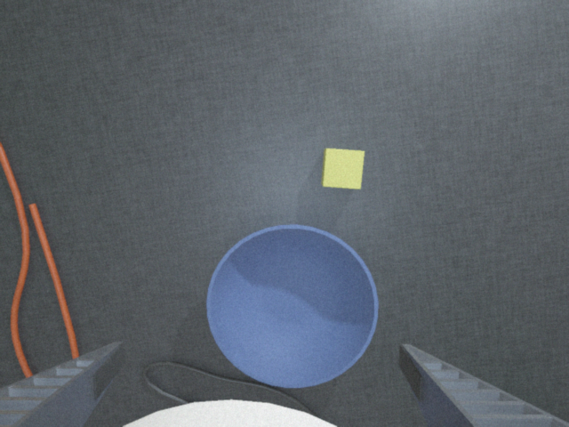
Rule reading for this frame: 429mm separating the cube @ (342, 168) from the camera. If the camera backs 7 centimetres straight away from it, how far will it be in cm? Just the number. 49.9
